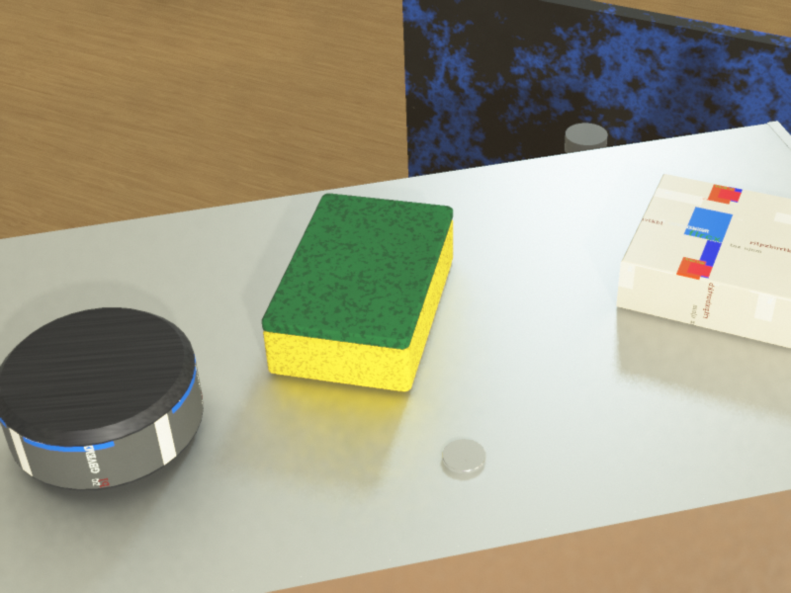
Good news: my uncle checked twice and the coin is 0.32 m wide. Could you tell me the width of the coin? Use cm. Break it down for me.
0.32 m can't be right, so I'll go by the picture.
Distance from the camera ≈ 50.9 cm
Endpoints: (442, 456), (485, 456)
Apparent size = 485 − 442 = 43 px
Focal length ≈ 1210 px
Actual size = distance from the camera × apparent size / focal length = 50.9 × 43 / 1210 = 1.8 cm
